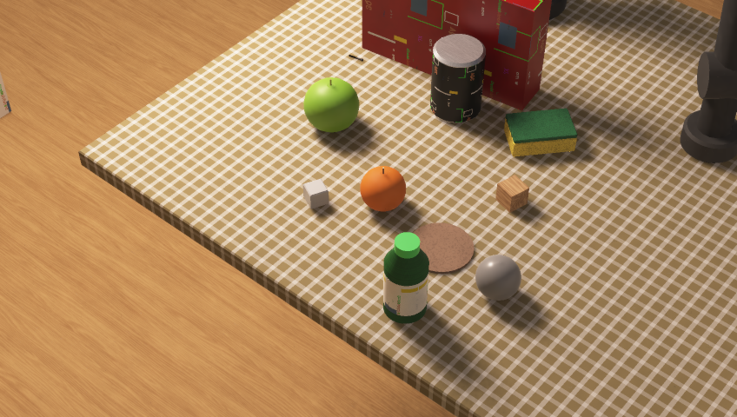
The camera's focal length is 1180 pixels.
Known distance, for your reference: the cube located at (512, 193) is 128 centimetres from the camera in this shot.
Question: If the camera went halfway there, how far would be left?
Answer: 64 centimetres

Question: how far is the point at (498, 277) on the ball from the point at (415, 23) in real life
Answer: About 39 centimetres

